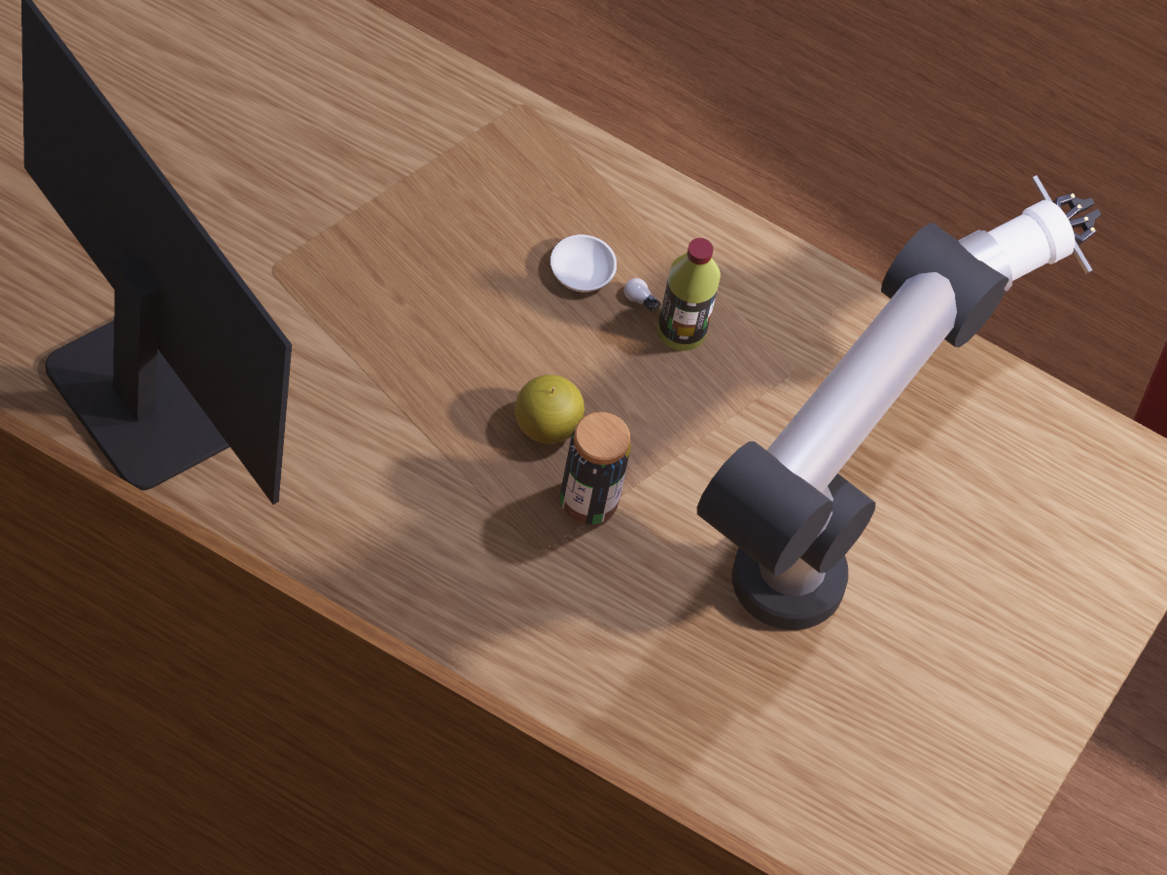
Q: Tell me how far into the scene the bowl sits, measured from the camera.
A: 5.1 m
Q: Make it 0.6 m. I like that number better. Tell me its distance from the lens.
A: 5.1 m
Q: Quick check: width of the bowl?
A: 0.08 m
